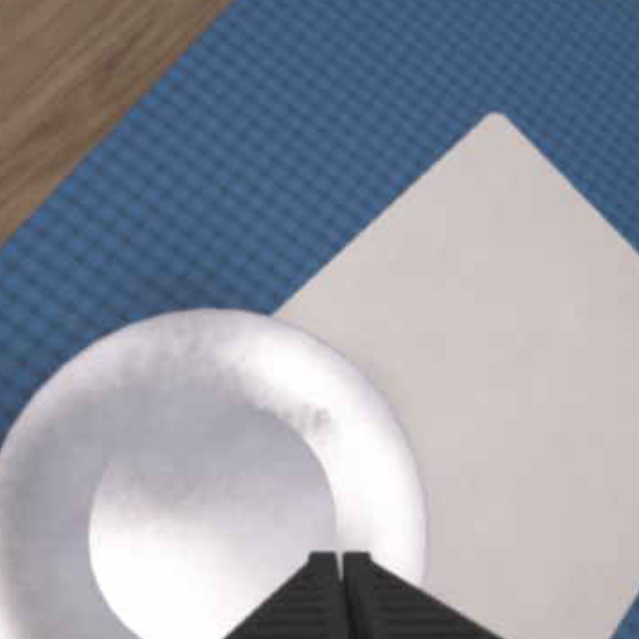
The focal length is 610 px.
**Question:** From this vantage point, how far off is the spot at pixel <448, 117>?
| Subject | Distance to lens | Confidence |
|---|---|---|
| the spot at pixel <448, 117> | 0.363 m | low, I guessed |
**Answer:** 0.47 m

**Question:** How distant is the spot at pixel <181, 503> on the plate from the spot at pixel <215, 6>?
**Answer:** 1.419 m

